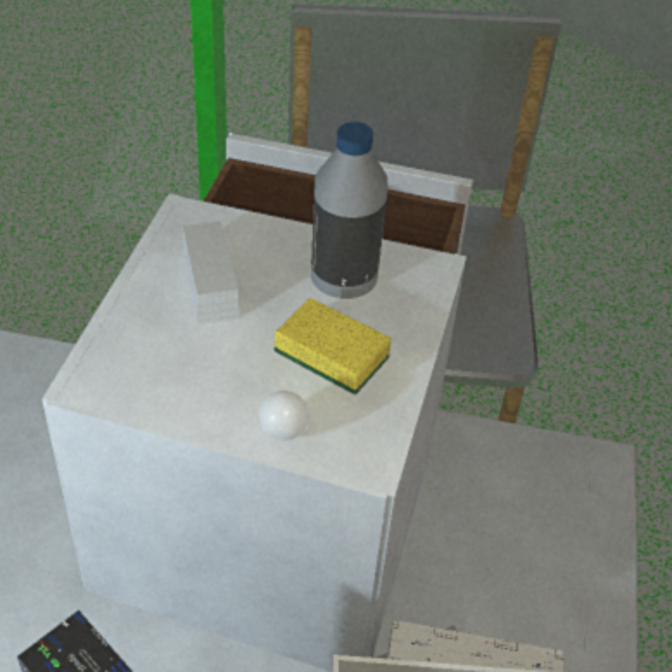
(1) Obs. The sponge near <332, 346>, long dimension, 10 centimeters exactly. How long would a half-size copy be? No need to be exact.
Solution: 5 centimeters
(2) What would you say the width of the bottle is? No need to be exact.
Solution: 7 centimeters
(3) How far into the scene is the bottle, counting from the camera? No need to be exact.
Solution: 102 centimeters
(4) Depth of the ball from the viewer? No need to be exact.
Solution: 94 centimeters
